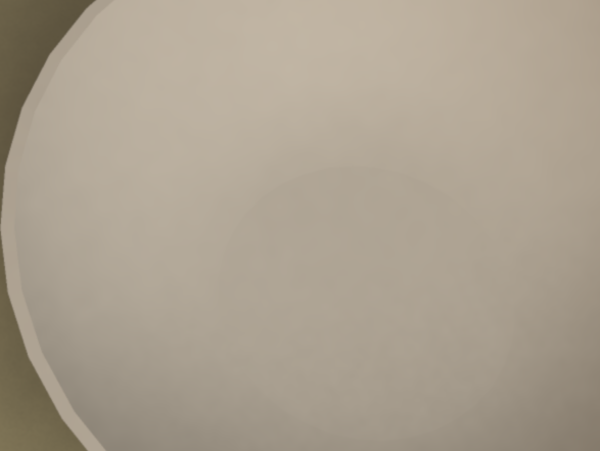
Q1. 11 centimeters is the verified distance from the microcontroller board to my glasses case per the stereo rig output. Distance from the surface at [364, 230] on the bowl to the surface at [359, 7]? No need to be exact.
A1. Going straight from the surface at [364, 230] on the bowl to the surface at [359, 7] covers 6 centimeters.

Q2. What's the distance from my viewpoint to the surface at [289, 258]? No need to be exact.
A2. The surface at [289, 258] is at a depth of 46 centimeters.

